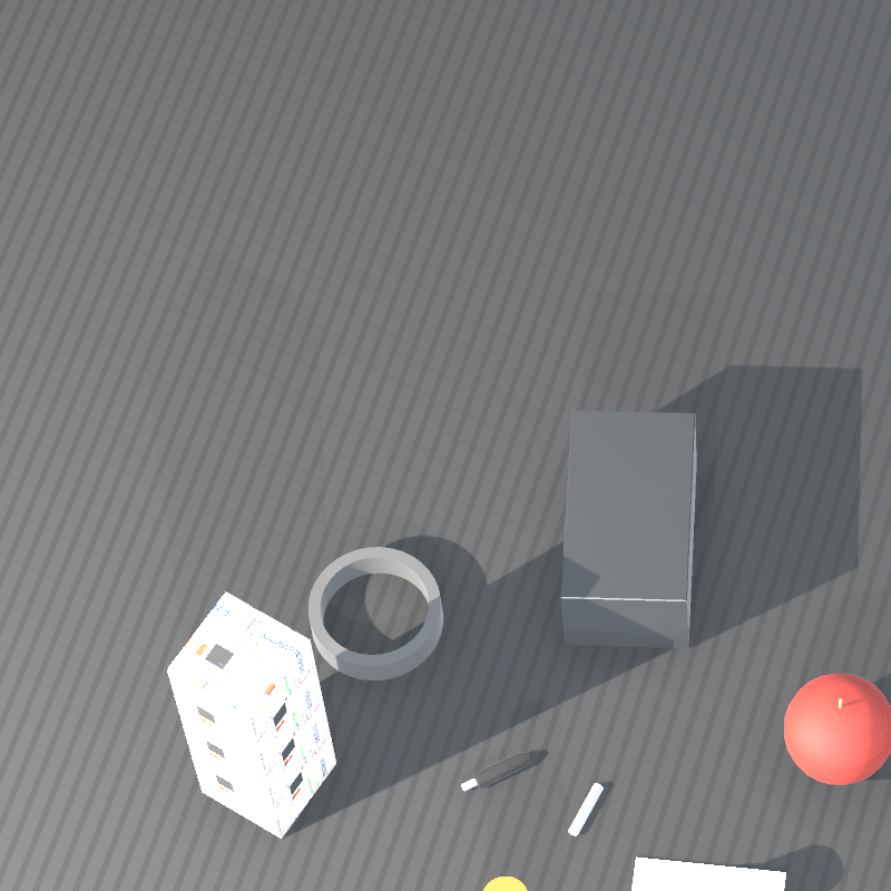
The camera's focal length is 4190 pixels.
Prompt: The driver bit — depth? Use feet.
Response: 9.4 feet

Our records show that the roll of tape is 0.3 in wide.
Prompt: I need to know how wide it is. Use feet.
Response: 0.3 in can't be right. It looks like about 0.3 feet.

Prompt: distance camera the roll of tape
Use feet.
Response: 9.7 feet

